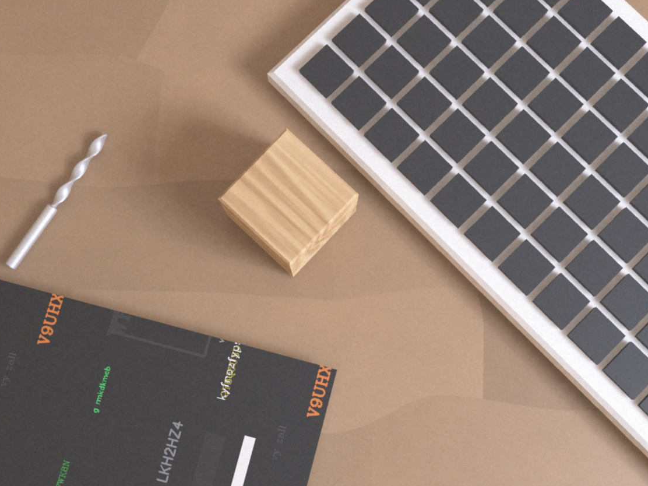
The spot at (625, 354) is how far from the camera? It's roughly 0.357 meters from the lens.
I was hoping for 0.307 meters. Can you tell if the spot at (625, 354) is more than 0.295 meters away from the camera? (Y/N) Y
